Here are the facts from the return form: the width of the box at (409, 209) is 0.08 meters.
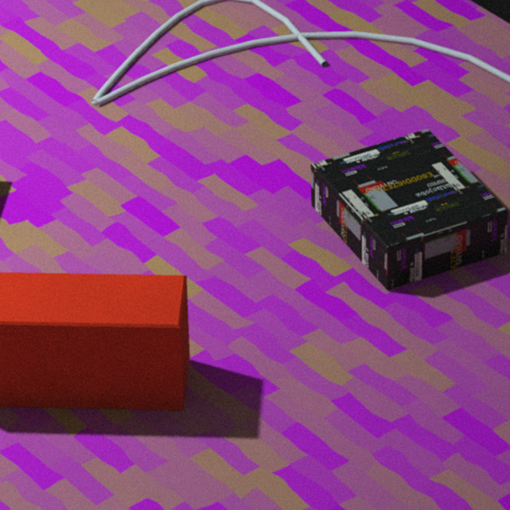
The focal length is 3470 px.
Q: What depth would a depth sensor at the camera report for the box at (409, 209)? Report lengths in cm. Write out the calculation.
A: True size = 8.0 cm (as stated)
Edge pixels: (335, 231), (482, 185)
Size in pixels = sqrt((482 - 335)^2 + (231 - 185)^2) = 154 px
Depth = focal length * true size / size in pixels = 3470 * 8.0 / 154 = 180.3 cm
